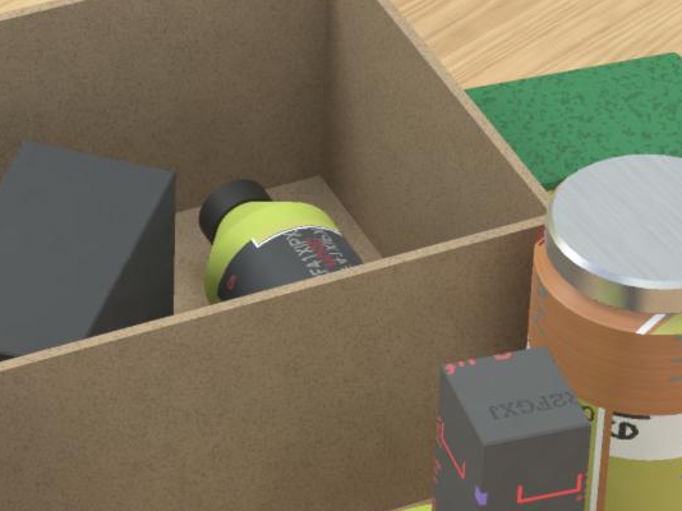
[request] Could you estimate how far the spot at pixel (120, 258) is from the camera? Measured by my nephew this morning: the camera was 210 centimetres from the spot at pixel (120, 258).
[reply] 210 centimetres.
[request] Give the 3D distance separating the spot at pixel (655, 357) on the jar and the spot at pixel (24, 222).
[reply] 30 centimetres.
